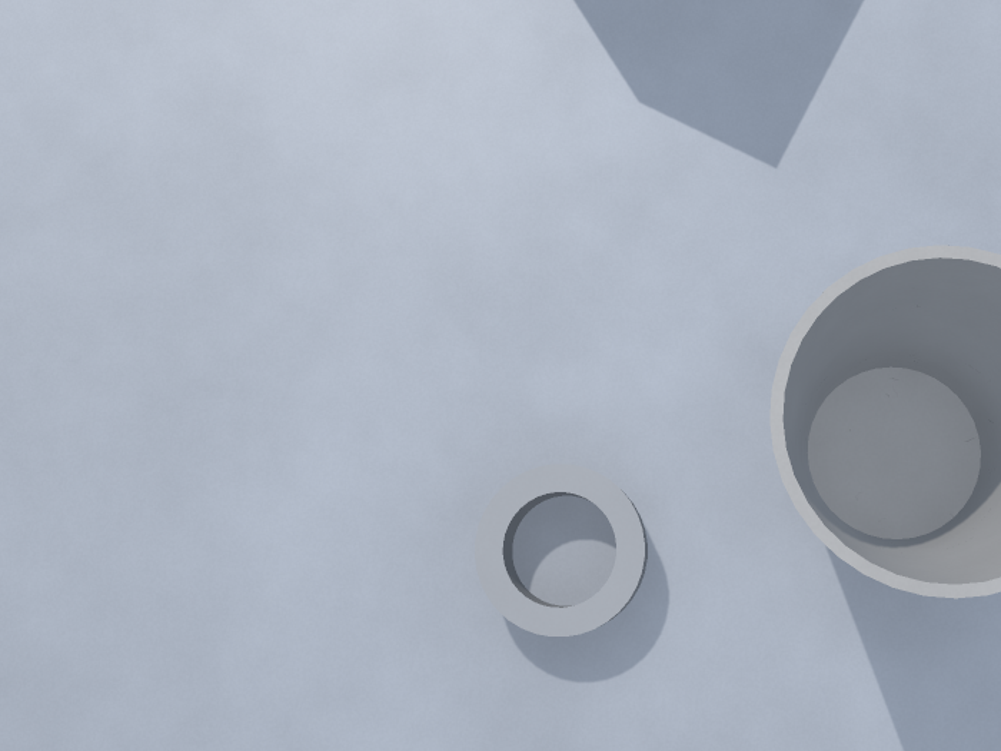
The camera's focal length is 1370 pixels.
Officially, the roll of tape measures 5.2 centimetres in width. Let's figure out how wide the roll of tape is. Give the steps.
Real size = 5.2 cm (from the question)
Answer: 5.2 cm
